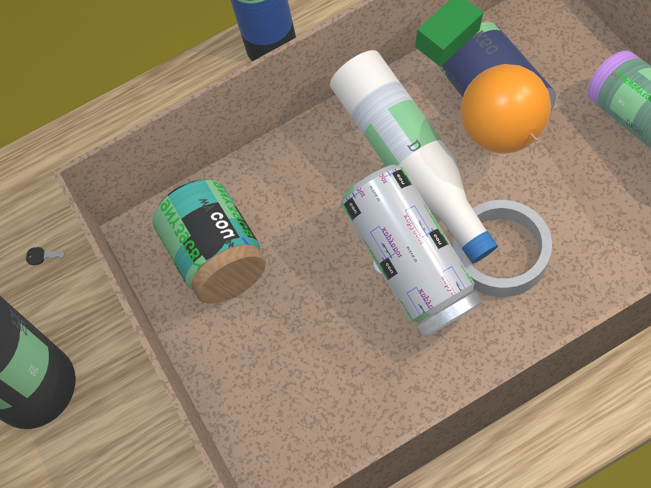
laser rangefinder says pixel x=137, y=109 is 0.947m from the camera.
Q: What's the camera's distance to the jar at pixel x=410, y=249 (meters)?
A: 0.756
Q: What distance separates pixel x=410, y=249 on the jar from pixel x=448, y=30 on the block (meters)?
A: 0.208
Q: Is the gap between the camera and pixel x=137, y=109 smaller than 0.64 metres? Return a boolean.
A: false
